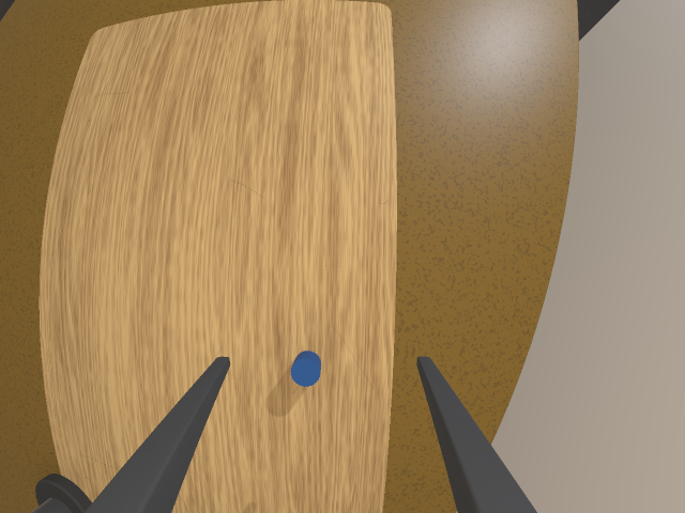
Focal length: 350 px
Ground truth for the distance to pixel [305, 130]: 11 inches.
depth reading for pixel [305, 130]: 11 inches
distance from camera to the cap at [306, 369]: 9.3 inches
